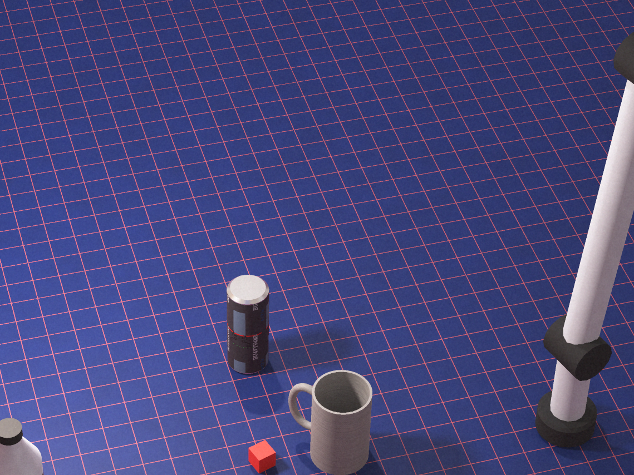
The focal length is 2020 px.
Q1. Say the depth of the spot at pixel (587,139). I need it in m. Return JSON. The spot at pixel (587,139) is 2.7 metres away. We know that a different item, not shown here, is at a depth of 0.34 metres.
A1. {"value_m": 2.7}

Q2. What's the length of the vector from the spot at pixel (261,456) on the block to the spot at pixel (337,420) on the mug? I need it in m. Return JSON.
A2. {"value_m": 0.11}

